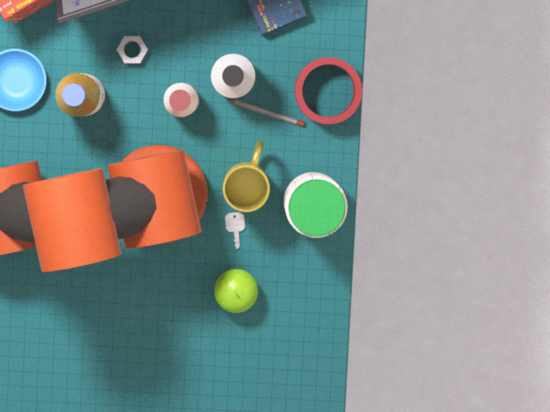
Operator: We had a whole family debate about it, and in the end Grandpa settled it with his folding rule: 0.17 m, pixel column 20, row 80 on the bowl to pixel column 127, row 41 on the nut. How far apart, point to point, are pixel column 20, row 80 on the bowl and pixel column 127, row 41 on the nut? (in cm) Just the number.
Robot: 17
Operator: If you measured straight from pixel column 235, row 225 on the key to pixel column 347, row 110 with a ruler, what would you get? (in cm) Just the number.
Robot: 24
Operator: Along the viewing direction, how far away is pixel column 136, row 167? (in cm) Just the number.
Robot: 254
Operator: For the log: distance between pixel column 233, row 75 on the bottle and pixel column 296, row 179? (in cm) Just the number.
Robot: 20
